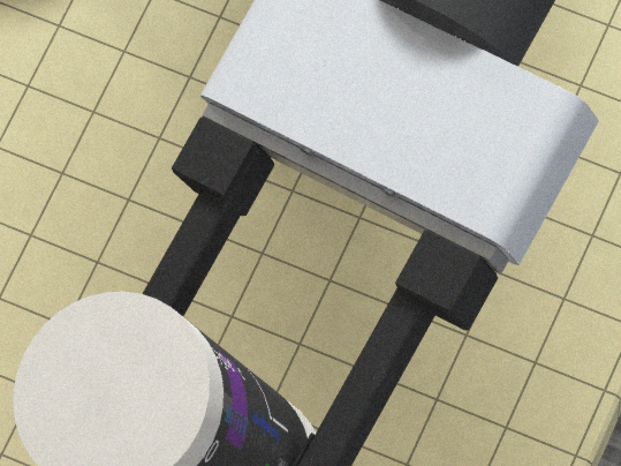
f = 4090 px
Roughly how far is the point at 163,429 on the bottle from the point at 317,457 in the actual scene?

approximately 0.3 ft

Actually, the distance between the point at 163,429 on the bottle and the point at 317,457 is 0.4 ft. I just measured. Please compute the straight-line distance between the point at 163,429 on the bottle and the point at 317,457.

0.4 ft

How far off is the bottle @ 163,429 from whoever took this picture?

approximately 5.6 ft

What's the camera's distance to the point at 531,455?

approximately 7.5 ft

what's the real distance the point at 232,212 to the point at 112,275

approximately 1.6 ft

